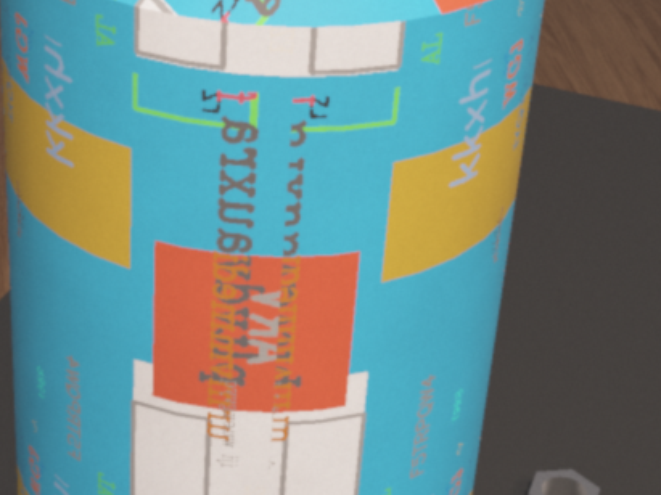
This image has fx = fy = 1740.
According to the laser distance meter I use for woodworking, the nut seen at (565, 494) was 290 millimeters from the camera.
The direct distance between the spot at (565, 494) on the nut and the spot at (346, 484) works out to 69 millimeters.
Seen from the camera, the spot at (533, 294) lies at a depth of 345 millimeters.
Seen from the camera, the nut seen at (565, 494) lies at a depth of 290 millimeters.
